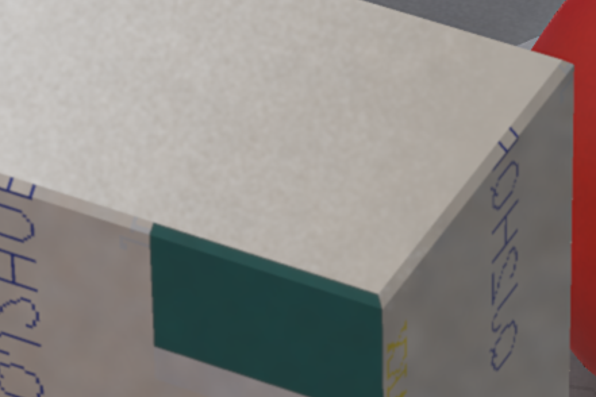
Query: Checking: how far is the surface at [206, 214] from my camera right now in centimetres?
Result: 49.9
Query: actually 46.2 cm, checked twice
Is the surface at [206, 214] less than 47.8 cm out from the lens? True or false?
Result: True
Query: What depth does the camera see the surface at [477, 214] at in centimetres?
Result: 46.7
